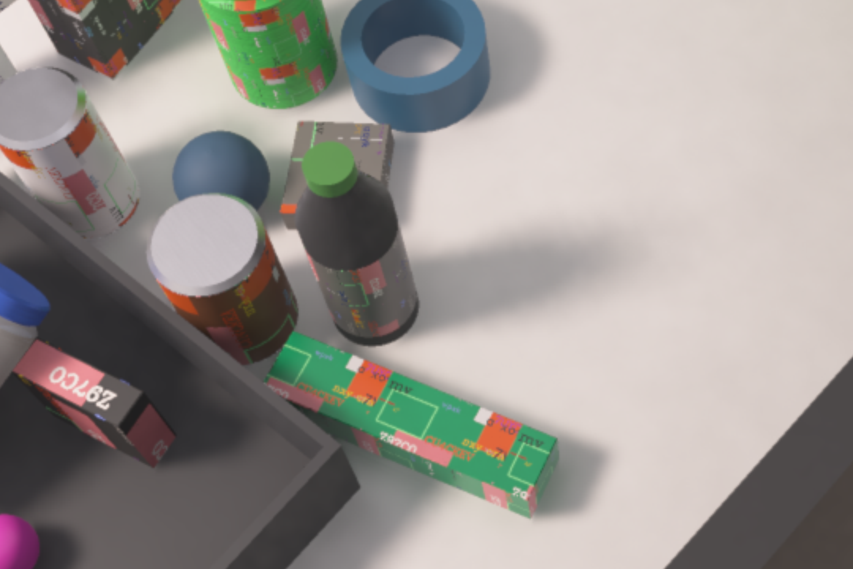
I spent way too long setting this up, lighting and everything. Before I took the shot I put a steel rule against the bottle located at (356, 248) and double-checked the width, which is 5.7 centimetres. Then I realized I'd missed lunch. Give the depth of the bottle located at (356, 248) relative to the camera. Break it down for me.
Actual size ≈ 5.7 cm (your figure)
Edge pixels: (308, 258), (398, 228)
Size in pixels = √((398 - 308)² + (258 - 228)²) = 95 px
Focal length ≈ 1330 px
Distance = focal length · actual size / size in pixels = 1330 · 5.7 / 95 = 79.8 cm
